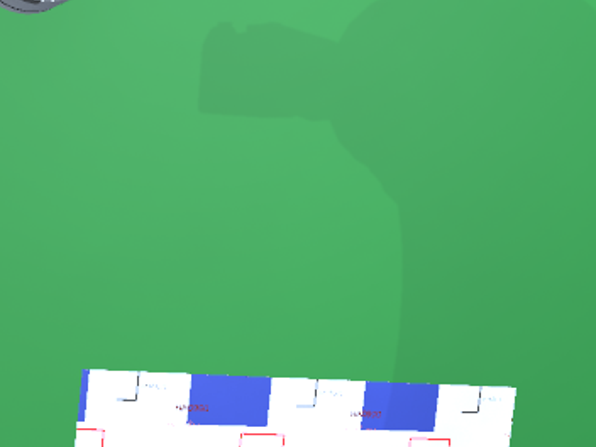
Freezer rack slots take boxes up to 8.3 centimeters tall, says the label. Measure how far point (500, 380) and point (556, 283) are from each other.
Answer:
5.4 centimeters
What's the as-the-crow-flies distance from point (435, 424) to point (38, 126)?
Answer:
23.2 centimeters
